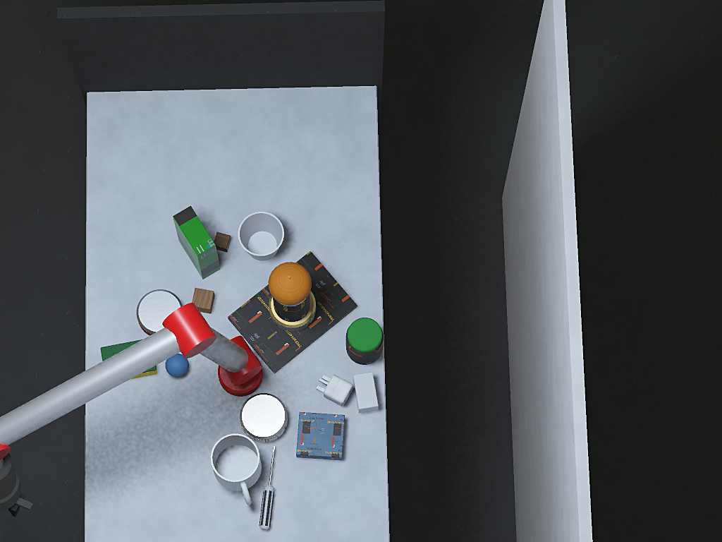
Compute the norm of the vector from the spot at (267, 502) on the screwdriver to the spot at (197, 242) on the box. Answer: 1.6 feet.
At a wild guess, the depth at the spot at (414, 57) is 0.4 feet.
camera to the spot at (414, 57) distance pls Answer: 17.4 feet.
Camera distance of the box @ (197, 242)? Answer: 13.7 feet.
